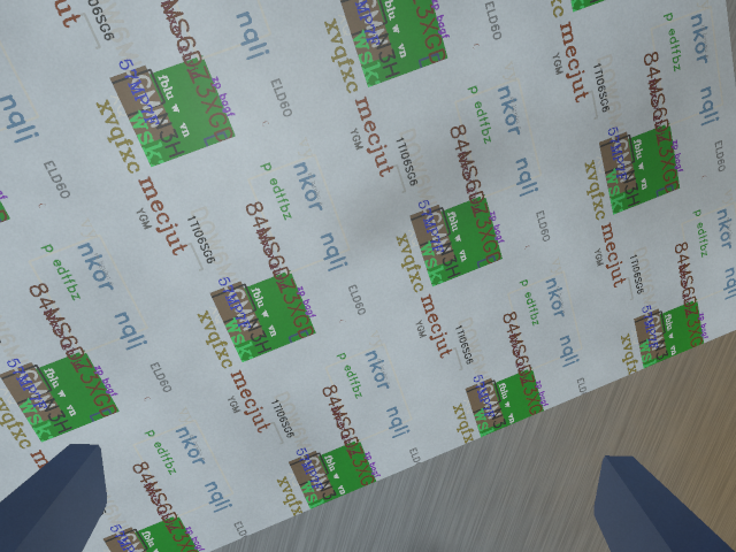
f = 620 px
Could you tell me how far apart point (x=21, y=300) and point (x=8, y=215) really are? roughly 2.7 centimeters
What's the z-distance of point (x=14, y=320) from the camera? roughly 19.1 centimeters
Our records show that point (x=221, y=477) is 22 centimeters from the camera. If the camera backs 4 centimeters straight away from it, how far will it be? 26 centimeters
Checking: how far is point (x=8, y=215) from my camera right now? roughly 18.1 centimeters
